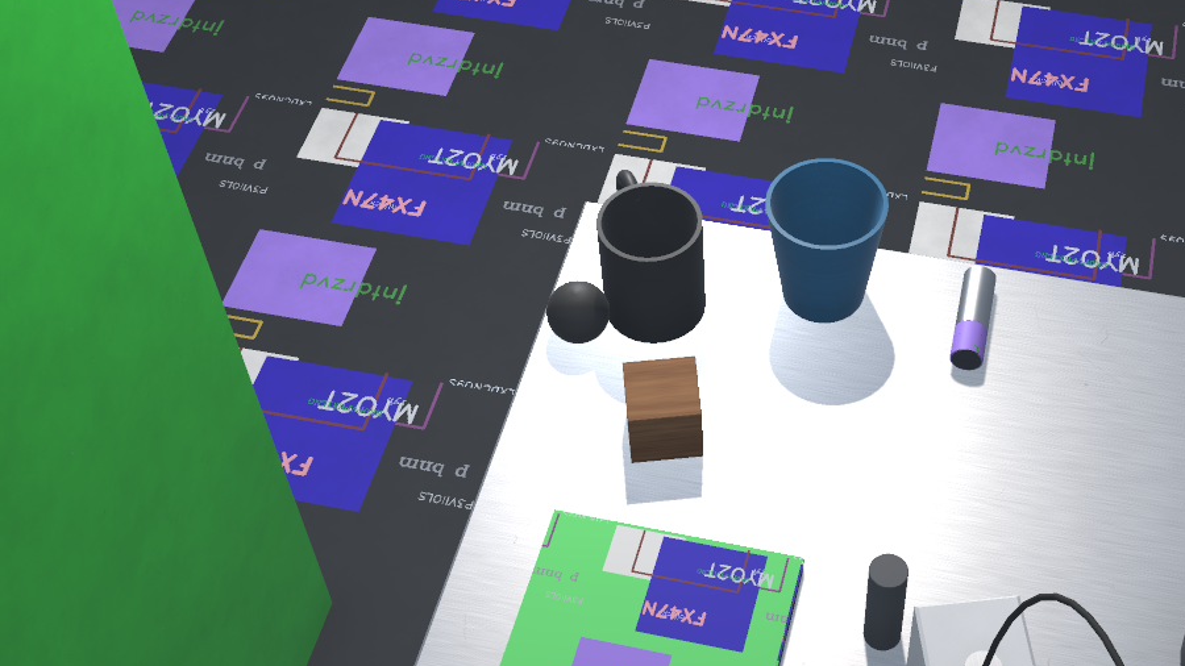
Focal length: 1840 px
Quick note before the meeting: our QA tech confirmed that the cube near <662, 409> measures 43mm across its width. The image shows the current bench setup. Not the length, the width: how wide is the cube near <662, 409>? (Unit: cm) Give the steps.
Real size: about 4.3 cm (given)
So the width is 4.3 cm.
